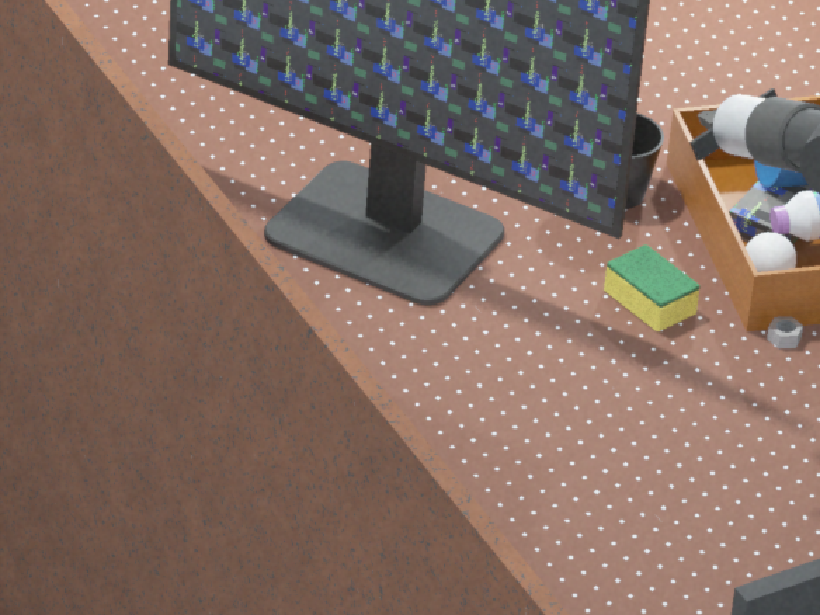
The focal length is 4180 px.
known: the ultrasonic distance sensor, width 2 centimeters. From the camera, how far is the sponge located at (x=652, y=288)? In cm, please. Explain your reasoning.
Physical size ≈ 6.7 cm
Edges: (632, 312), (670, 263)
Size in pixels = √((670 - 632)² + (312 - 263)²) = 62 px
Depth = focal length × physical size / size in pixels = 4180 × 6.7 / 62 = 451.7 cm
